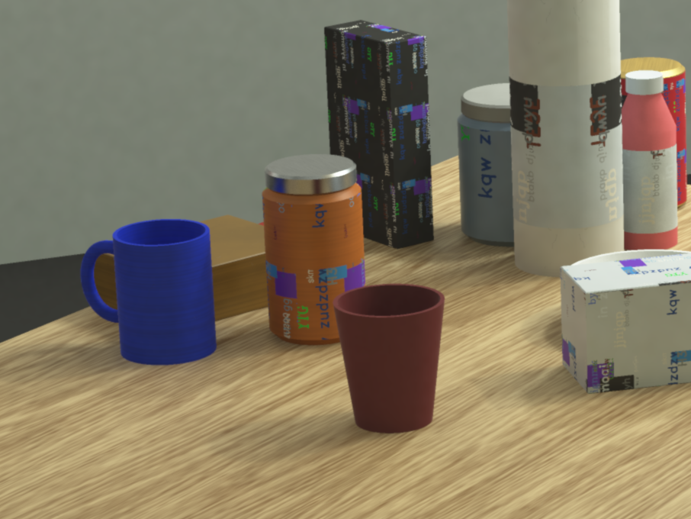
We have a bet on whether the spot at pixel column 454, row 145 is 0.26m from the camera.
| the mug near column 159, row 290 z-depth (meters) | 2.24 |
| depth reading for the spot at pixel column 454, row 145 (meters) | 5.87 |
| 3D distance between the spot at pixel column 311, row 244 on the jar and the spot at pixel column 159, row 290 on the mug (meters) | 0.12 |
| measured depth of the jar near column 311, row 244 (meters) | 2.26 |
